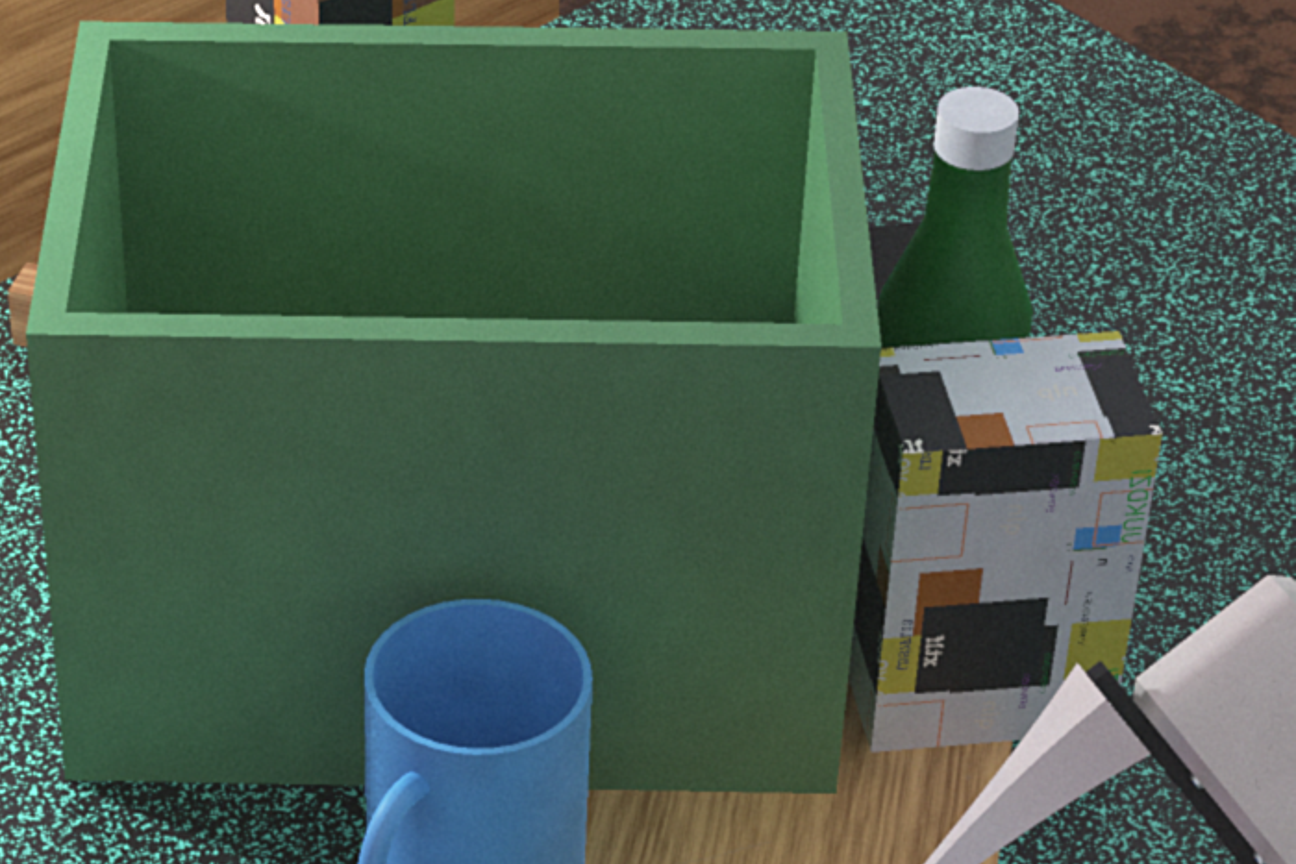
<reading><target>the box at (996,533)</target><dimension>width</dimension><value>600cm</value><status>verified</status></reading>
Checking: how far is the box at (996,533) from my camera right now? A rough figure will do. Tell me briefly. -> About 140cm.
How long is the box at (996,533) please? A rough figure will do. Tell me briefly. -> 16cm end to end.
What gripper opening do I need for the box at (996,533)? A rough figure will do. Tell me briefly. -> I think there's been a mix-up: it looks like 10cm, not 600cm.
